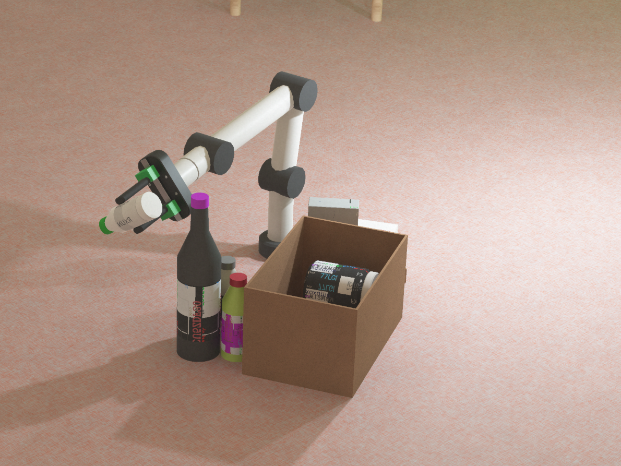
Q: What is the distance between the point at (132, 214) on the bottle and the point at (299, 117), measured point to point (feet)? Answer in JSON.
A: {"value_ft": 1.6}
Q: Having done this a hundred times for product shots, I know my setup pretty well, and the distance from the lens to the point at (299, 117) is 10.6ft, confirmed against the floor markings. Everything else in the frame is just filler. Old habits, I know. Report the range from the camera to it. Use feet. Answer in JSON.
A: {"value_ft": 10.6}
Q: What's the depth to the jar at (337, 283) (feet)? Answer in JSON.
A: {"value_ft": 9.9}
